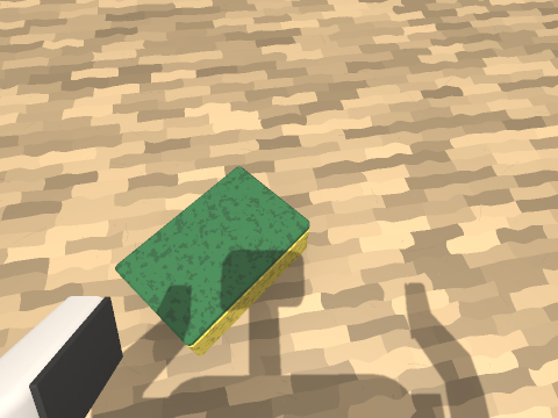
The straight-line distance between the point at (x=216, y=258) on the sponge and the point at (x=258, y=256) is 2.1 cm.
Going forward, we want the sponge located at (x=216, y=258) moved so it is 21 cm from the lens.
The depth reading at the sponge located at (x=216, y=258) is 20 cm.
